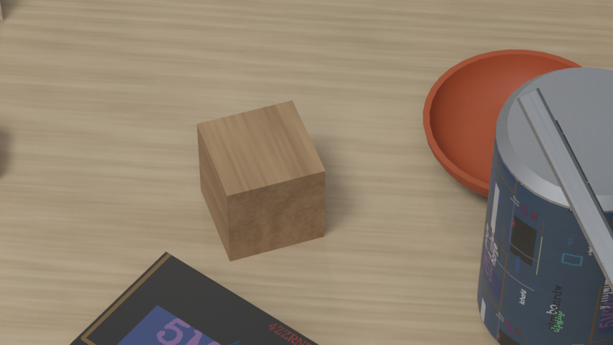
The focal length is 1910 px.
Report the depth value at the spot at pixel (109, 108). 879 mm
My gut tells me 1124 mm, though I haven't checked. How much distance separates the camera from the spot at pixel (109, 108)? 879 mm
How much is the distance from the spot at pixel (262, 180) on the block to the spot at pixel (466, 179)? 91 mm
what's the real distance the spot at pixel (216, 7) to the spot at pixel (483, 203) 174 mm
